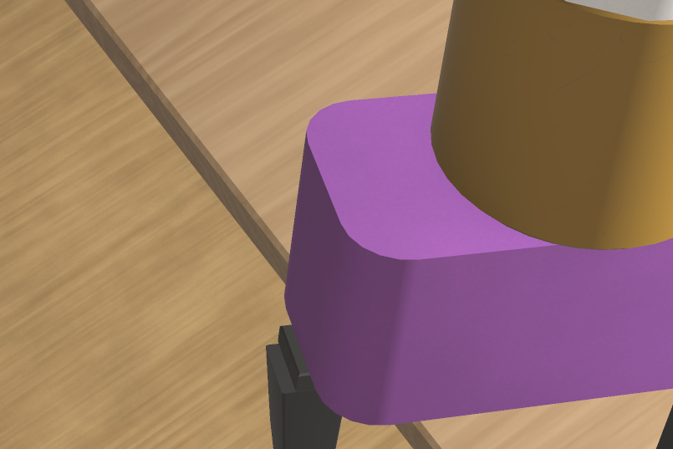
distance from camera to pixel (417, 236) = 0.493 m
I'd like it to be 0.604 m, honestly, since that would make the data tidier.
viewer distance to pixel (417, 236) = 0.493 m
